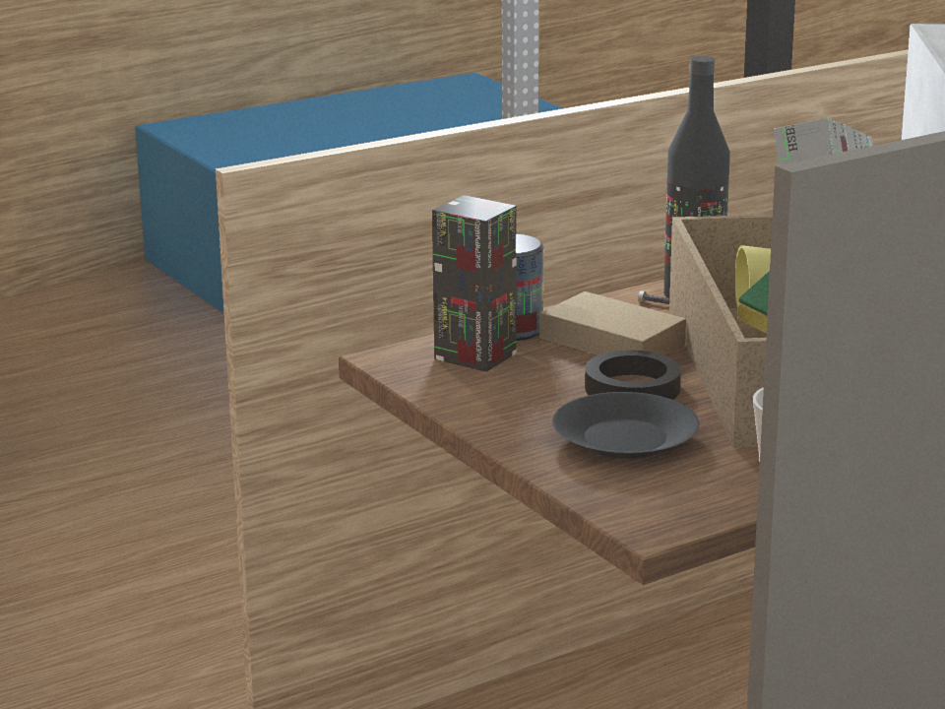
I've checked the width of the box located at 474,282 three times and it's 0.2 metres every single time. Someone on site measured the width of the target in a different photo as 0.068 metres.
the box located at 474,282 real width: 0.2 metres.
